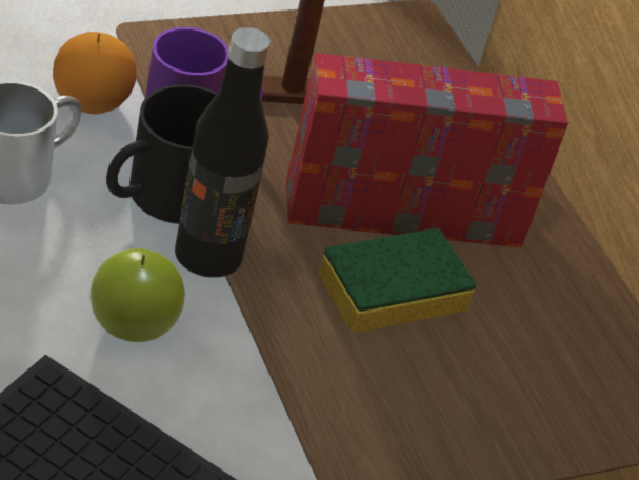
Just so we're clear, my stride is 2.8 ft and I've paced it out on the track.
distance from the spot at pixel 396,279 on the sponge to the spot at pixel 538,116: 0.6 ft
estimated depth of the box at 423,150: 4.6 ft
